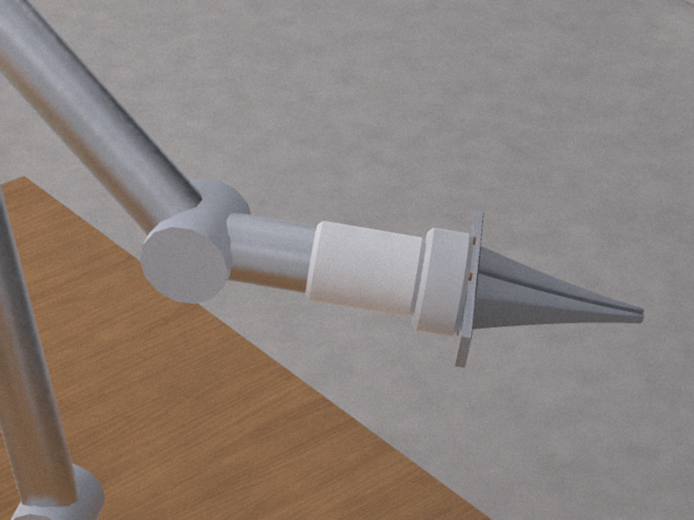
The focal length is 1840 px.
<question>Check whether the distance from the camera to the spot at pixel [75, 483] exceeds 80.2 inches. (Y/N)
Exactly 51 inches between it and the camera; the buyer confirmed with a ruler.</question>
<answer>N</answer>
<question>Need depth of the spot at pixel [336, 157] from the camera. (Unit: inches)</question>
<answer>around 131 inches</answer>
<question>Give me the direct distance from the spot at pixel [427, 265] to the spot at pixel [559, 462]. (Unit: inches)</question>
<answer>around 61.8 inches</answer>
